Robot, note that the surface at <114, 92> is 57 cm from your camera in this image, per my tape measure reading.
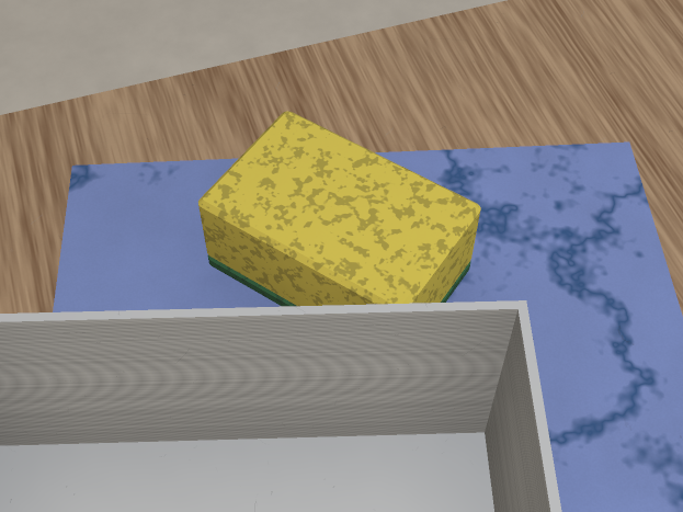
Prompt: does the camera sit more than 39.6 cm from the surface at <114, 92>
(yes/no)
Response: yes

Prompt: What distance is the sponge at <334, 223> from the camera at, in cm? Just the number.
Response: 44.8

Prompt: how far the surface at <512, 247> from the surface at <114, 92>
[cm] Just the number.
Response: 24.4

